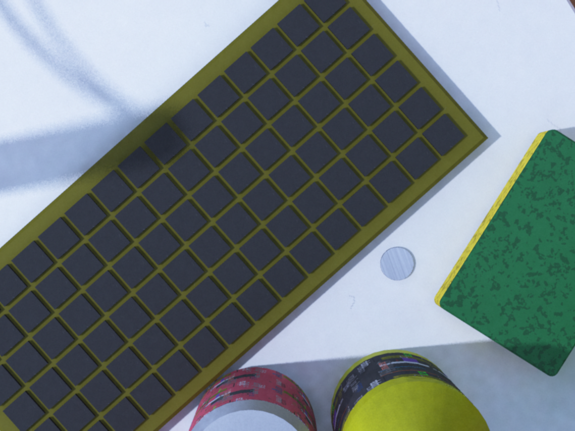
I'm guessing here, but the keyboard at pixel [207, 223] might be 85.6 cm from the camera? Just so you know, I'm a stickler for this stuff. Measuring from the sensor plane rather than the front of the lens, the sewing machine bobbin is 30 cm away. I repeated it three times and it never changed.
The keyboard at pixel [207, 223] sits 69.1 cm from the camera.
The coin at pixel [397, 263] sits 70.4 cm from the camera.
